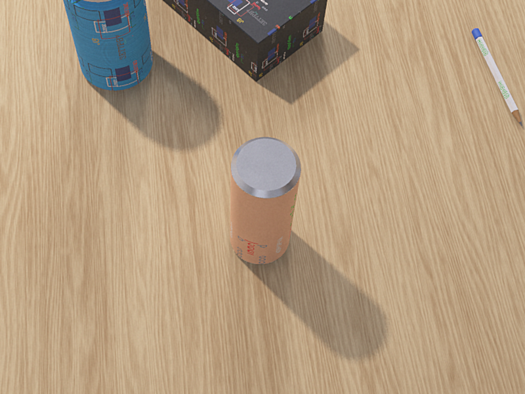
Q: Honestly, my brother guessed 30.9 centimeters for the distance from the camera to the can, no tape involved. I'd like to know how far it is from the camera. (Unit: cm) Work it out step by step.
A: Real size ~ 5.1 cm
Opposite edges: (230, 199), (295, 202)
Size in pixels = sqrt((295 - 230)**2 + (202 - 199)**2) = 65 px
Focal length ~ 810 px
Distance from the camera = focal length * real size / size in pixels = 810 * 5.1 / 65 = 63.6 cm
